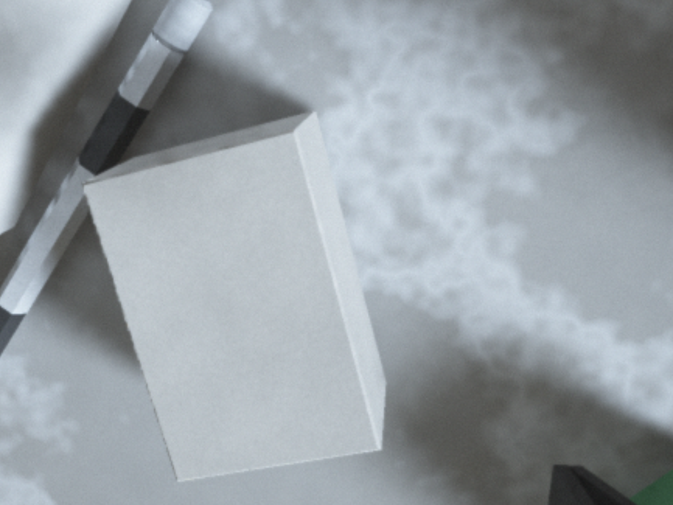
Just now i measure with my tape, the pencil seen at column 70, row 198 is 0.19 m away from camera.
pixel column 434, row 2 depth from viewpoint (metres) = 0.178
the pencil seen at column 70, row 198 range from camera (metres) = 0.19
